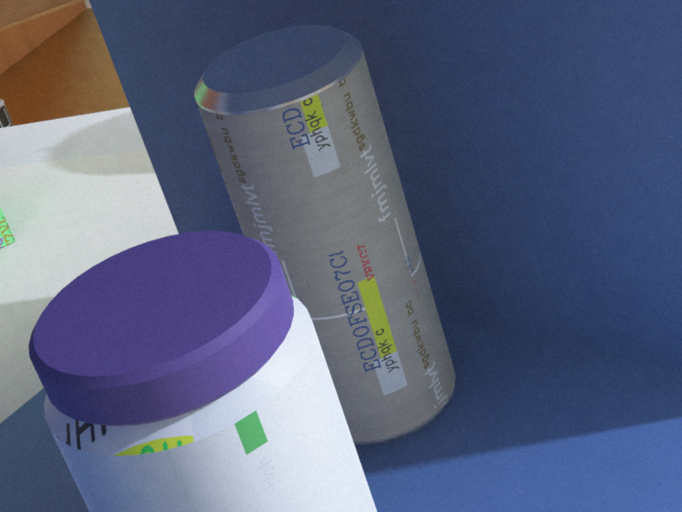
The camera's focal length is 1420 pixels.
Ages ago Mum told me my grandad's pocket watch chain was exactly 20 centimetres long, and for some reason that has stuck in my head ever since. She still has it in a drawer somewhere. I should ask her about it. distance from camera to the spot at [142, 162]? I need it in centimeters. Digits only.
75.2
